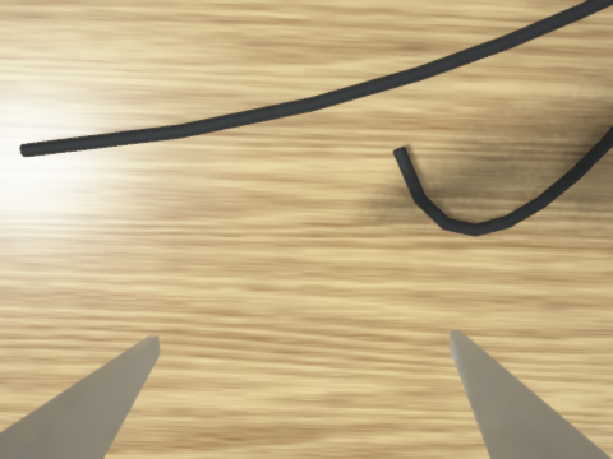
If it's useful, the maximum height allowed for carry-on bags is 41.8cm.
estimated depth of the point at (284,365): 27.2cm
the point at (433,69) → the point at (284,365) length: 15.9cm
